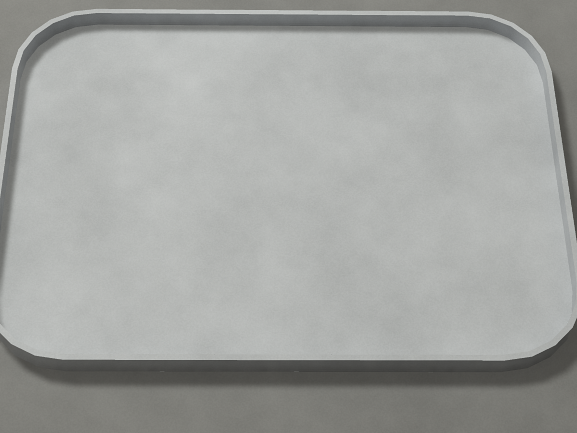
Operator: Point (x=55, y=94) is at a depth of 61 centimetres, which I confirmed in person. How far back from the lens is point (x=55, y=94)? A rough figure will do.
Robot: 61 centimetres.
